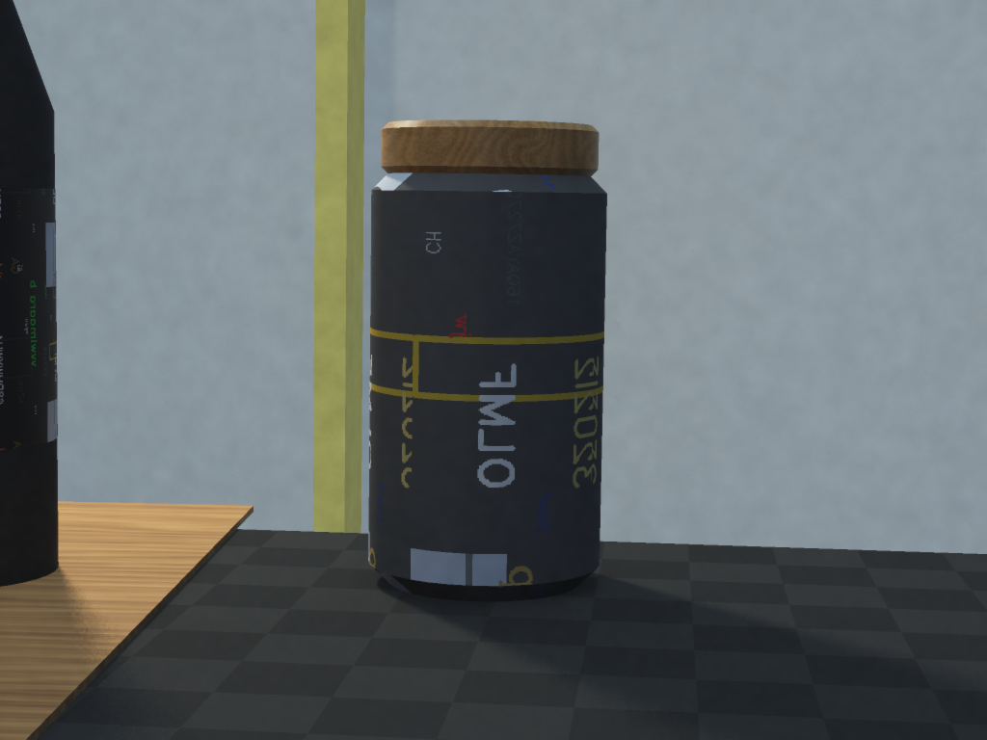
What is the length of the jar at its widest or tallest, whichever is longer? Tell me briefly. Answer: Roughly 137 millimeters.
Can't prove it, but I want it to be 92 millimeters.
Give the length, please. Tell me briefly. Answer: Roughly 137 millimeters at its longest.
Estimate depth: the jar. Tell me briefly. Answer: About 498 millimeters.
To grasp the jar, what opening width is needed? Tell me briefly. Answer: My estimate is 68 millimeters.
